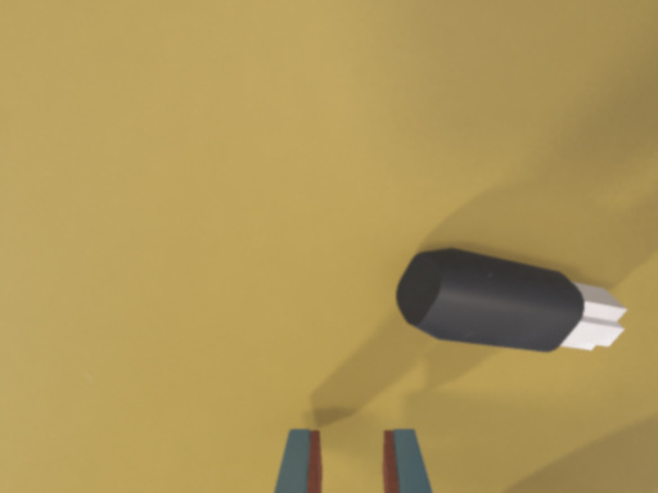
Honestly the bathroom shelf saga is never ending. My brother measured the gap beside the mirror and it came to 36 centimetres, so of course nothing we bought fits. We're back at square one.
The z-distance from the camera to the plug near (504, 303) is 8 centimetres.
